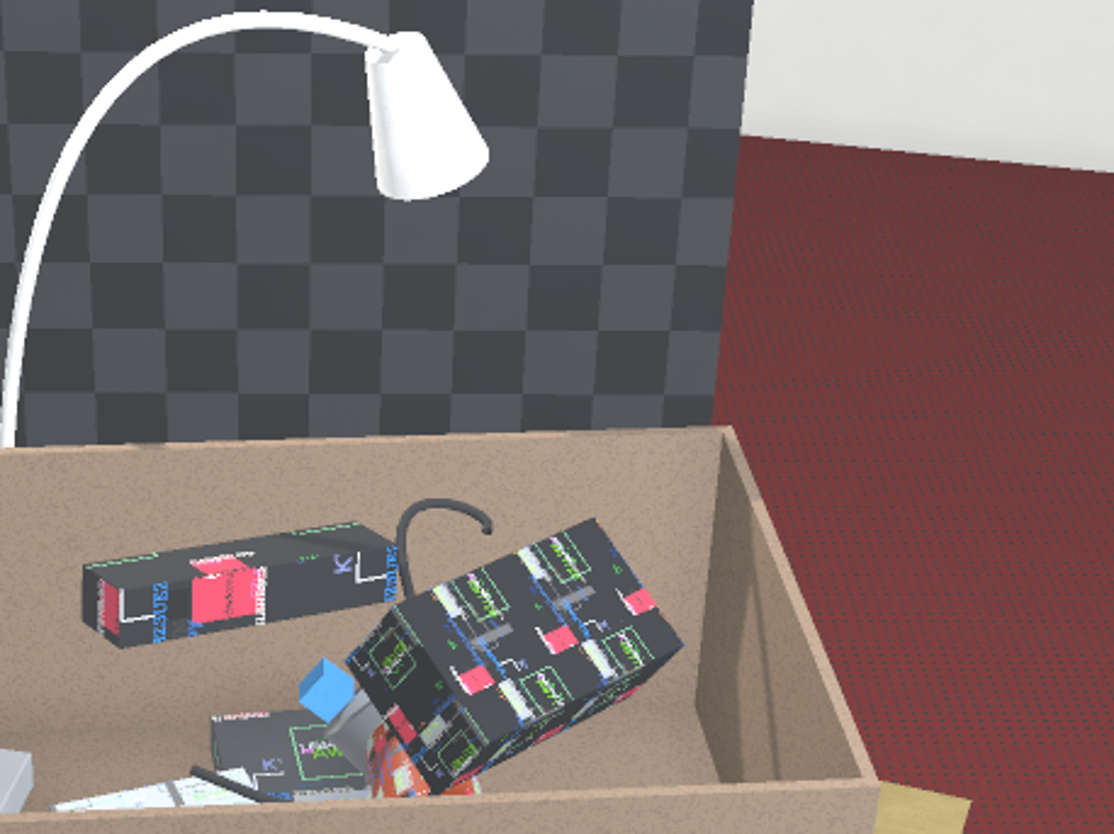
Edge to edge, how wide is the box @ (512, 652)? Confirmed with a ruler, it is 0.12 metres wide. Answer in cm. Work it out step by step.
True span ≈ 12.0 cm (as stated)
Answer: 12.0 cm
